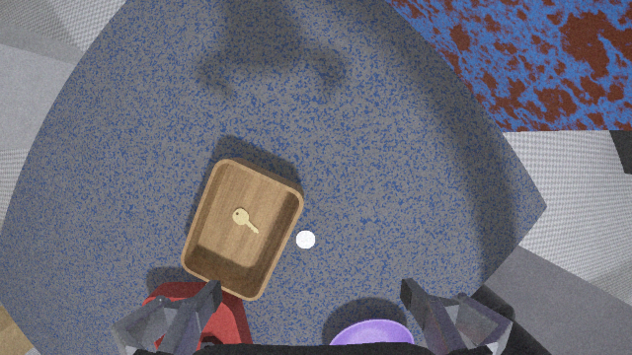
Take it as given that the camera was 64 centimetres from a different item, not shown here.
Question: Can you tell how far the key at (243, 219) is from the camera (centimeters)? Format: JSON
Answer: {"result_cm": 36}

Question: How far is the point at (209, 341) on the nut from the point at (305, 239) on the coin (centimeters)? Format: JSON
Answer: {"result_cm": 22}

